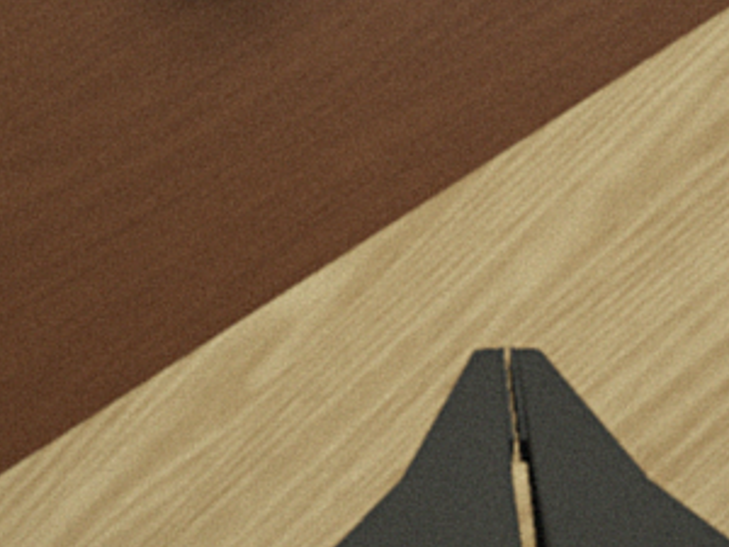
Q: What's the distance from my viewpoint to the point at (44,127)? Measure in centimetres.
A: Somewhere near 21.6 centimetres.
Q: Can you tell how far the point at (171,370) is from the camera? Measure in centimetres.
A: About 22.4 centimetres.
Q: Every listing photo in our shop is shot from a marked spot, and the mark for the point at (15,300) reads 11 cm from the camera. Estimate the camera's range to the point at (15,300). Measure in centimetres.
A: From what you told me, 11 centimetres.
